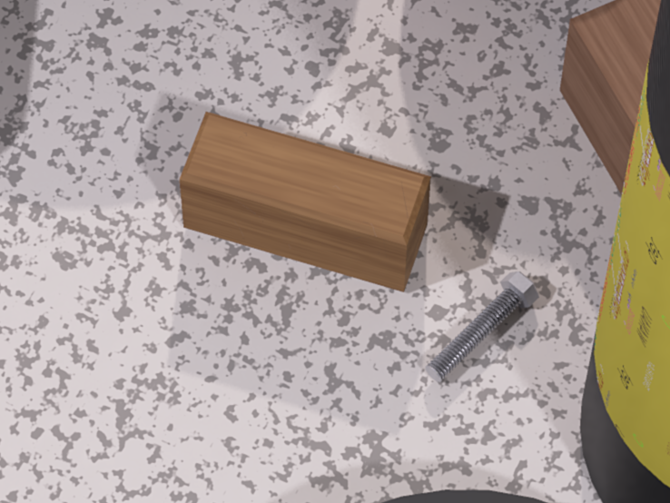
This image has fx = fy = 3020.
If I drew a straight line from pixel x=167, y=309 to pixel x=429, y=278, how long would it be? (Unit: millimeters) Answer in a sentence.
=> The vector from pixel x=167, y=309 to pixel x=429, y=278 has a length of 60 millimeters.
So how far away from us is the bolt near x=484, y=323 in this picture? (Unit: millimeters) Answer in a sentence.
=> Seen from the camera, the bolt near x=484, y=323 lies at a depth of 675 millimeters.
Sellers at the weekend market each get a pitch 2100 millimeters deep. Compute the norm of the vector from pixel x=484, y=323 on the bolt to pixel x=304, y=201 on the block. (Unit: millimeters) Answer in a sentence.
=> The 3D distance between pixel x=484, y=323 on the bolt and pixel x=304, y=201 on the block comes to 49 millimeters.
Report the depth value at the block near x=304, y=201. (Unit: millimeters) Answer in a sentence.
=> The depth of the block near x=304, y=201 is 665 millimeters.
